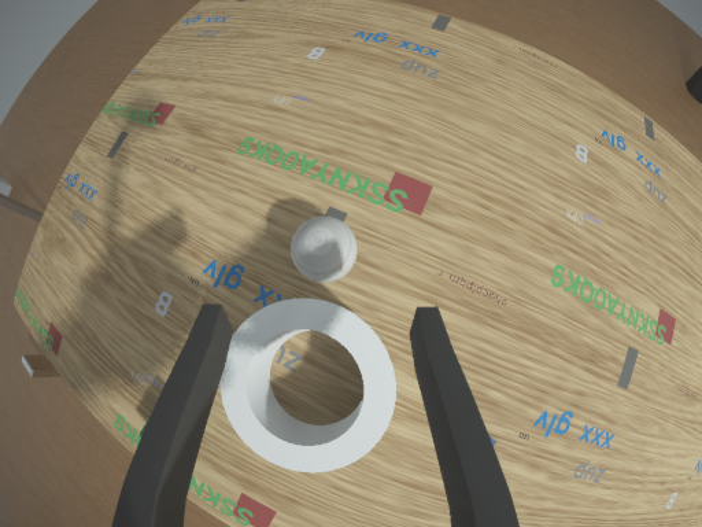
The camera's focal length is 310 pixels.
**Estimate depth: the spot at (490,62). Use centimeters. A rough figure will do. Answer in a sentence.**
The camera is separated from the spot at (490,62) by 28 cm.

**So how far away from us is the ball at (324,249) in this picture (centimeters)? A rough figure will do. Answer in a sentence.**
Seen from the camera, the ball at (324,249) lies at a depth of 20 cm.

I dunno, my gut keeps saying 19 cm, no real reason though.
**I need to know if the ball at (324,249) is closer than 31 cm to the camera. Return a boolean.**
True

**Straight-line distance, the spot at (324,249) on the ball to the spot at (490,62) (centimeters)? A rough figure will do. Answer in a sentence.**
The segment joining the spot at (324,249) on the ball and the spot at (490,62) has a length of 29 cm.

